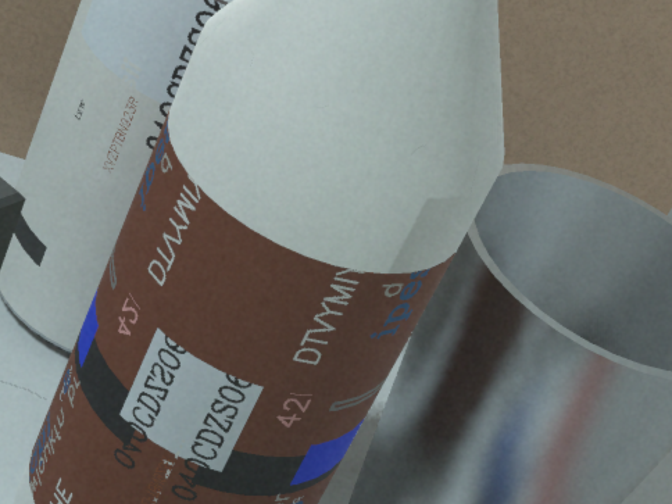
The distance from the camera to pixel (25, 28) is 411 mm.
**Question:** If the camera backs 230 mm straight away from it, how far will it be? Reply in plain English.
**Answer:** Going by the figure you gave, it's 641 mm.

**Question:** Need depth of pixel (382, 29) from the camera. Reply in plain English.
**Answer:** The camera is separated from pixel (382, 29) by 257 mm.

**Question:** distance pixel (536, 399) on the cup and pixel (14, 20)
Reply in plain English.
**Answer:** Going straight from pixel (536, 399) on the cup to pixel (14, 20) covers 174 mm.

